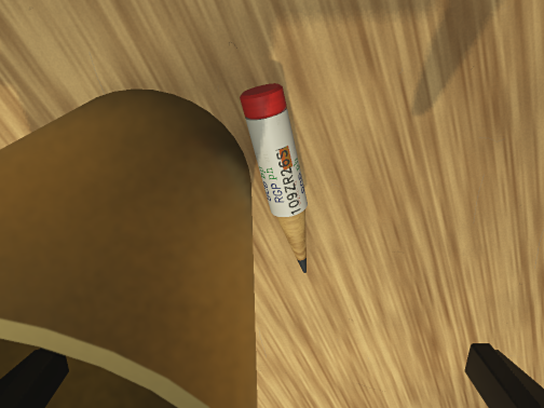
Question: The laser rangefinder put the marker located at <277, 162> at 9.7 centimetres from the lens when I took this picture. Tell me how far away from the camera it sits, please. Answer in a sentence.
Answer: The answer is 9.7 centimetres.

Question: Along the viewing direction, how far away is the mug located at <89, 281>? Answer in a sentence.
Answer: That's 3.4 centimetres.

